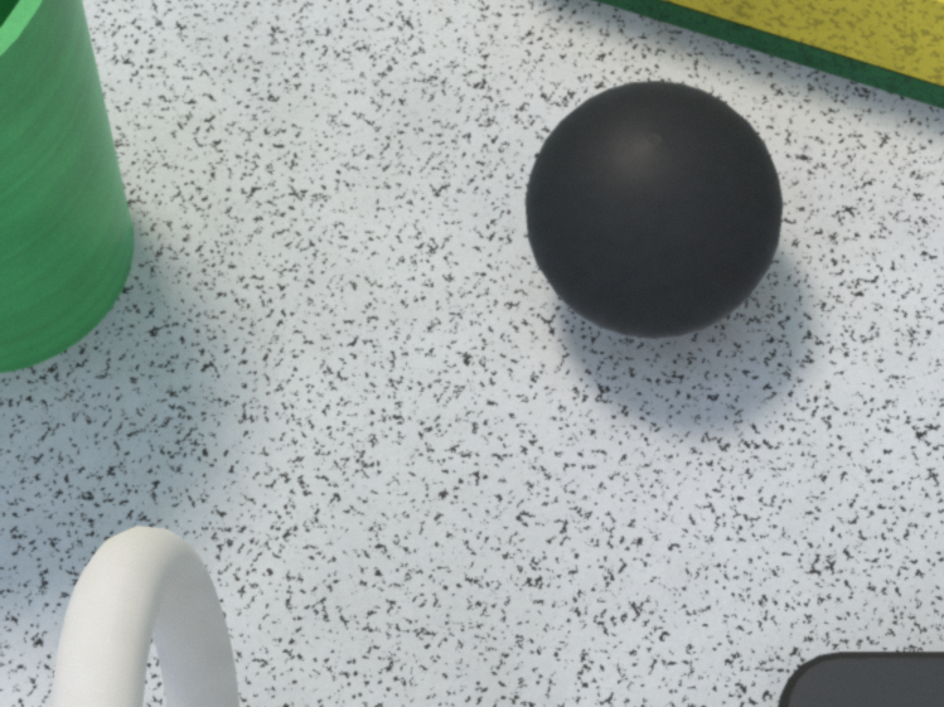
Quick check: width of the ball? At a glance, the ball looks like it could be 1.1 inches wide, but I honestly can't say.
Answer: 1.6 inches
